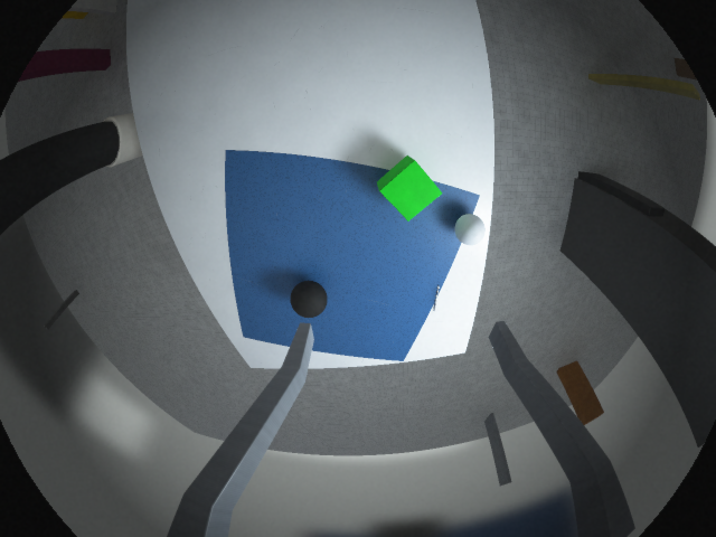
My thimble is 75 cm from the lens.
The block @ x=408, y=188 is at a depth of 24.9 cm.
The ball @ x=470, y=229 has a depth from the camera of 28 cm.
